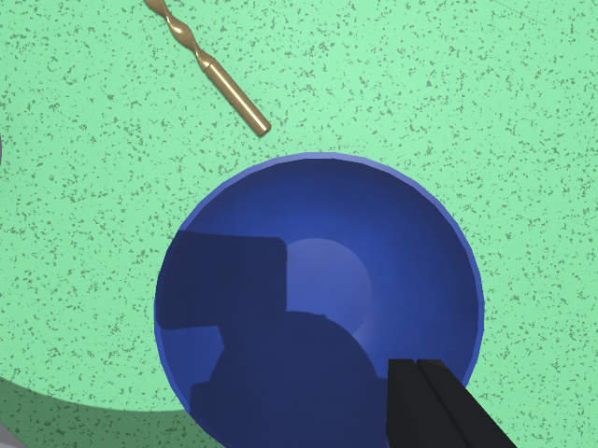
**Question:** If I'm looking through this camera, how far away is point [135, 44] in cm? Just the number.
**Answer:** 30.5

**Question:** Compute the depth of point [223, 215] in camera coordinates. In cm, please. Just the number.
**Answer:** 28.3

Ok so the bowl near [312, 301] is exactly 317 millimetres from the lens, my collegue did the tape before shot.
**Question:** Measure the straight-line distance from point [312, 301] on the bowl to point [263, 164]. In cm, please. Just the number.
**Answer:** 9.8

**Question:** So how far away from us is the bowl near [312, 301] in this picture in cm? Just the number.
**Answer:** 31.7

